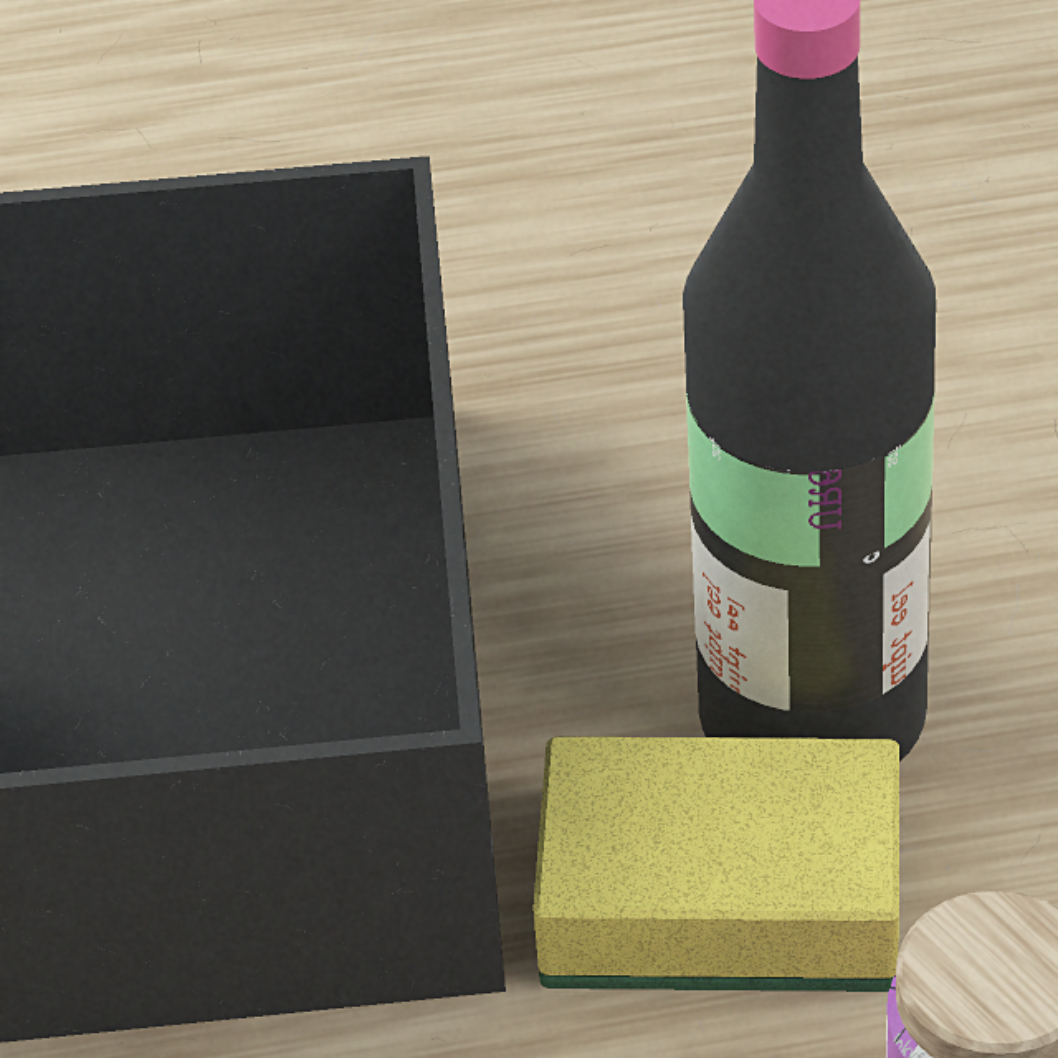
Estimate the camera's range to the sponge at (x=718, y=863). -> 4.1 feet.
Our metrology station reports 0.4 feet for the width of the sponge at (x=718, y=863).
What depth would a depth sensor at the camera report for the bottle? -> 4.3 feet.
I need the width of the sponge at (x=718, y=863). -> 0.4 feet.
